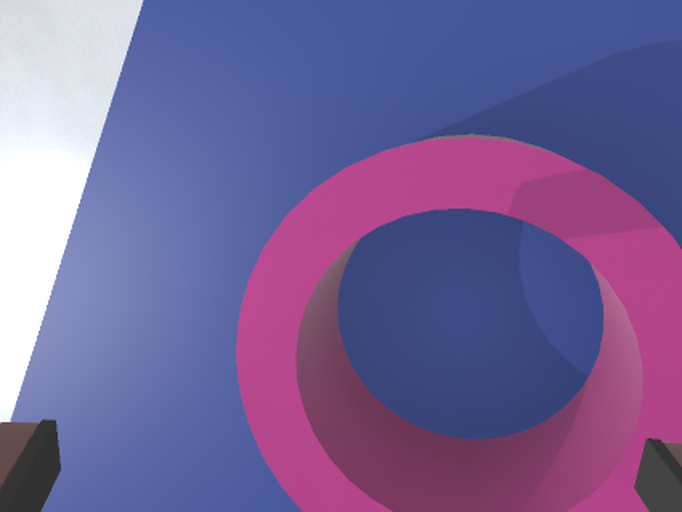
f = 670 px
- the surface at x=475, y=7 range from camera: 18.3cm
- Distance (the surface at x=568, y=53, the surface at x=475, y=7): 2.8cm
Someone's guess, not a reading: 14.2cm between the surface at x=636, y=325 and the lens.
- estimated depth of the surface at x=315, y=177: 20.2cm
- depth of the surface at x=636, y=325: 14.5cm
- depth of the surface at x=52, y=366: 23.4cm
